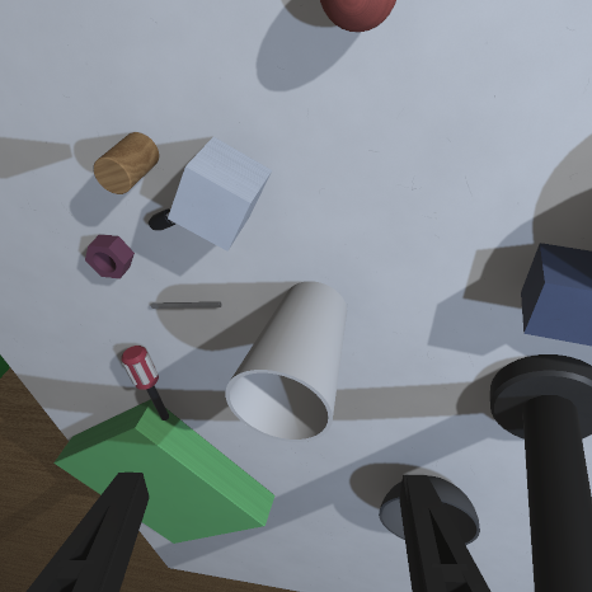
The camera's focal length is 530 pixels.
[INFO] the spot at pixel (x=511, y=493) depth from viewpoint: 526mm
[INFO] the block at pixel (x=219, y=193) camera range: 332mm
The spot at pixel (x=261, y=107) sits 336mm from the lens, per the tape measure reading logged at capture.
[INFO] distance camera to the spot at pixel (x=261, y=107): 336mm
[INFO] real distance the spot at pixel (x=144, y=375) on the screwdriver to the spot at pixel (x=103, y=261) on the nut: 128mm
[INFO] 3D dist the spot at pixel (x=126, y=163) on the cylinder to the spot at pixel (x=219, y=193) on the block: 67mm
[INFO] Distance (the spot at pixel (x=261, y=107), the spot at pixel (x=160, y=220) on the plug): 122mm
